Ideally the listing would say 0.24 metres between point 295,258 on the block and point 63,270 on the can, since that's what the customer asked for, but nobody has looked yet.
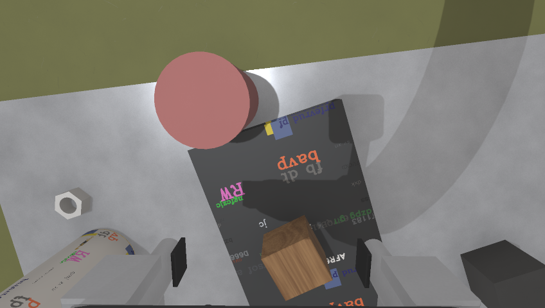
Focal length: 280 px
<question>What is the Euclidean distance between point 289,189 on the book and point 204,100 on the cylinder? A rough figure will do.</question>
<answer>About 0.11 metres apart.</answer>
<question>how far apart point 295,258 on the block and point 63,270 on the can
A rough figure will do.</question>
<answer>I'd say 0.18 metres.</answer>
